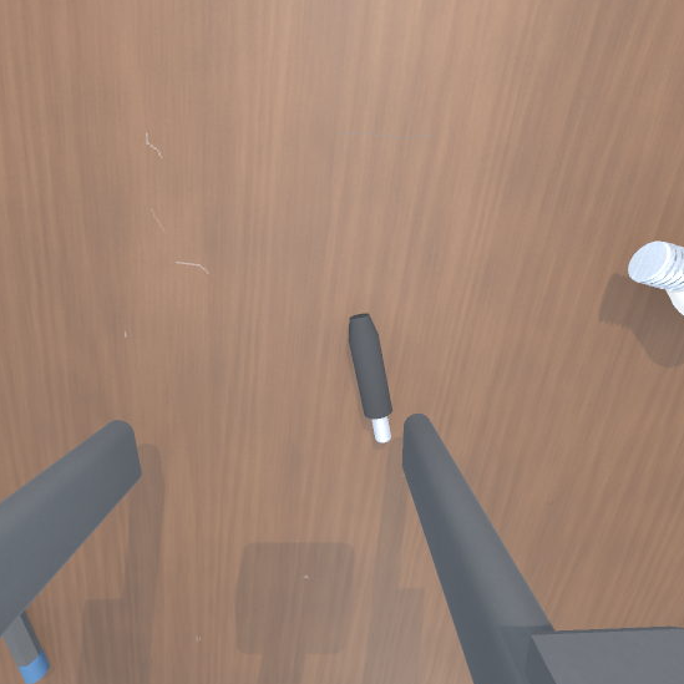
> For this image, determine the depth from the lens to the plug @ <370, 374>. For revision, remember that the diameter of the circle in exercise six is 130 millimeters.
104 millimeters
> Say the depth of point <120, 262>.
103 millimeters
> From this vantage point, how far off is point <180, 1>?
86 millimeters
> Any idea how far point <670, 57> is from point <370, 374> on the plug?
121 millimeters
